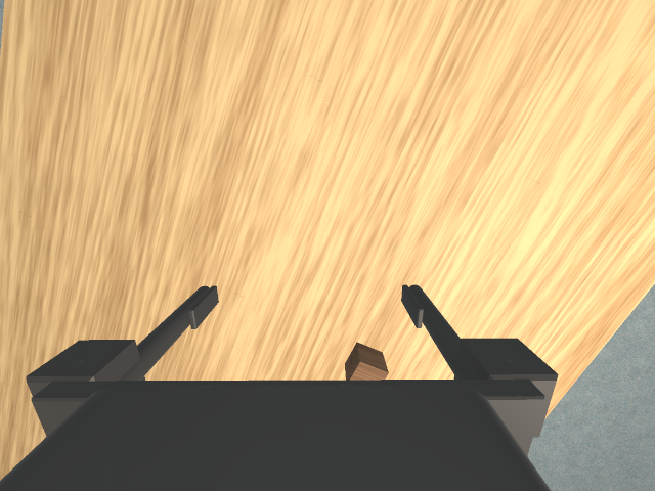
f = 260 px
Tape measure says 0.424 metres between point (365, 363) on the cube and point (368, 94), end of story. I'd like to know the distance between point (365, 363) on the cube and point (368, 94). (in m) 0.424 metres.
